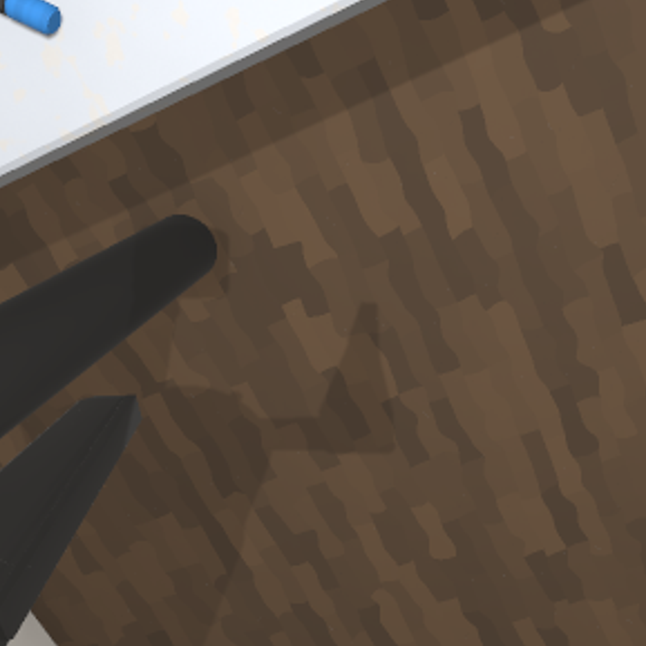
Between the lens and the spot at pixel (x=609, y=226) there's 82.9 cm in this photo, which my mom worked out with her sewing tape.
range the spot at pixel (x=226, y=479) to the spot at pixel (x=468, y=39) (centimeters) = 71
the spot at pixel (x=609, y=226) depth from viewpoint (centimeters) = 82.9
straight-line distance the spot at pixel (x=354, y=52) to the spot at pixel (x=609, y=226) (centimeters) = 37.8
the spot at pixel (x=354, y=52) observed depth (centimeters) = 82.5
